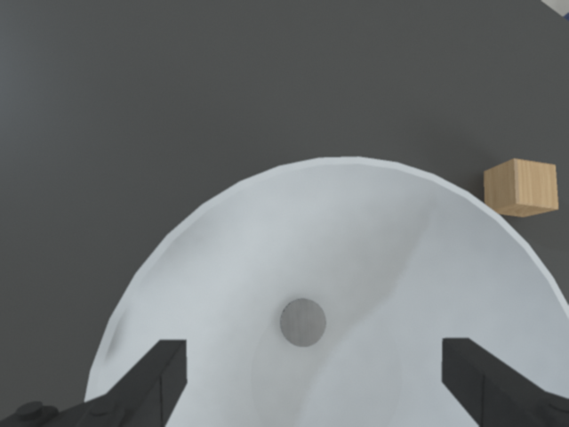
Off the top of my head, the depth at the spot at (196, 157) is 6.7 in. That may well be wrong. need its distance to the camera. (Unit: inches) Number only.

7.5

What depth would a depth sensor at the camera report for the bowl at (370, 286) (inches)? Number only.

7.3

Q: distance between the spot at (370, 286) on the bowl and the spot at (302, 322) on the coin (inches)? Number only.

1.6

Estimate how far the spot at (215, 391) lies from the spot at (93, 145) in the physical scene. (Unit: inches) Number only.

5.4

